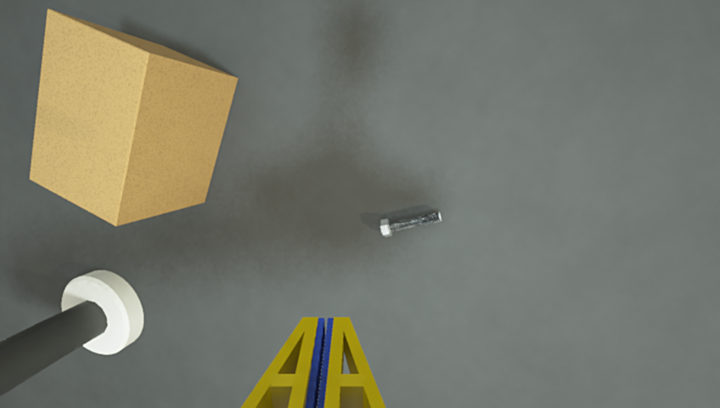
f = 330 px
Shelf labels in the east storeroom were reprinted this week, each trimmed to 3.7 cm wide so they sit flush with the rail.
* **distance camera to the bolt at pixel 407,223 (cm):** 25.8
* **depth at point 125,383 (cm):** 38.8
